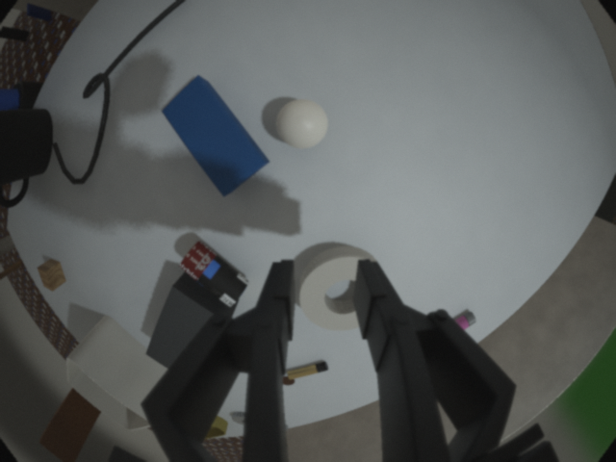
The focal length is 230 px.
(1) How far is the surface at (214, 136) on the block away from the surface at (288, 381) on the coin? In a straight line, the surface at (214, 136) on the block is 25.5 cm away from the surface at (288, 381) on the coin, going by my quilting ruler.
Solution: 25.5 cm
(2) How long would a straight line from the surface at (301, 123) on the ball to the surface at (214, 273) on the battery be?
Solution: 11.5 cm
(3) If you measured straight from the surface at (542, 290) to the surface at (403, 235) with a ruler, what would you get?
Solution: 57.3 cm
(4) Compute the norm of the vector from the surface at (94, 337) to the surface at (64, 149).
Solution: 21.3 cm
